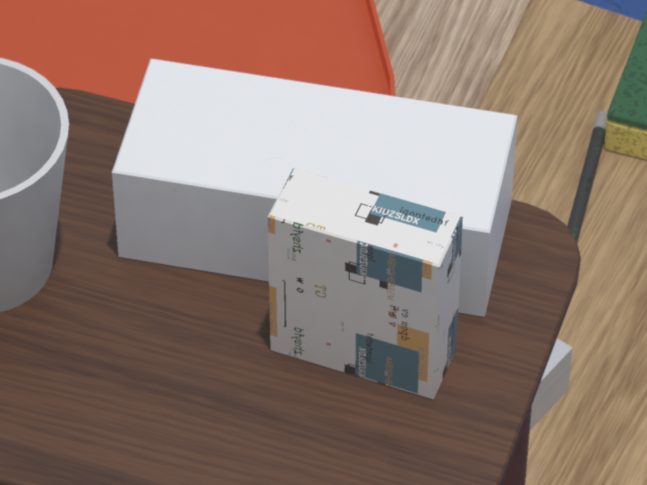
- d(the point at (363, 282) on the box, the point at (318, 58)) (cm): 56.7
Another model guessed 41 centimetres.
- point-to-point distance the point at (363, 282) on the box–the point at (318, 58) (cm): 56.7
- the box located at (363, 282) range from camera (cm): 119.7
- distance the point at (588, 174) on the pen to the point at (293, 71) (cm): 17.9
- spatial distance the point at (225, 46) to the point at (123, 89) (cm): 6.5
